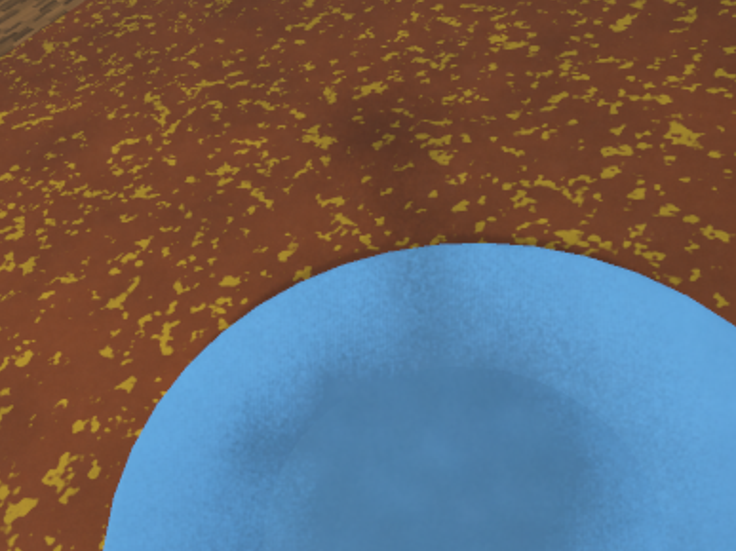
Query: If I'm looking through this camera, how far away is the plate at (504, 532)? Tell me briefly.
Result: Roughly 217 mm from the viewpoint.
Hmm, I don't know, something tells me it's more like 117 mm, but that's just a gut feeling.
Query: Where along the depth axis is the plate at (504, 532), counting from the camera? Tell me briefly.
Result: Estimated at 217 mm.
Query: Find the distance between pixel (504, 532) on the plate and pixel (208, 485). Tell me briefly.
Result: Close to 99 mm.
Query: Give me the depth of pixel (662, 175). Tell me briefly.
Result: Close to 335 mm.
